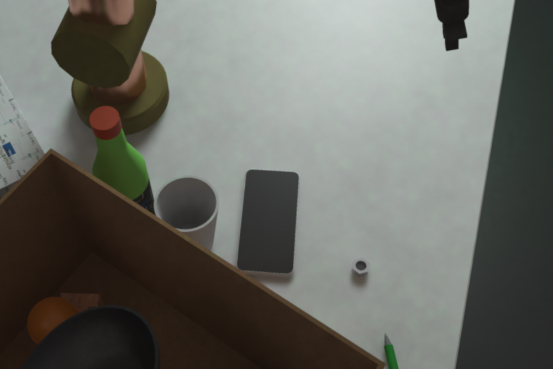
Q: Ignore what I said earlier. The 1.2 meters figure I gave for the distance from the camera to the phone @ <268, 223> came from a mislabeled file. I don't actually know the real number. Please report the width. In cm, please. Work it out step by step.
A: Depth ≈ 94.6 cm
Endpoints: (239, 221), (297, 224)
Size in the image = sqrt((297 - 239)^2 + (224 - 221)^2) = 58 px
Focal length ≈ 760 px
Actual size = depth * size in the image / focal length = 94.6 * 58 / 760 = 7.2 cm
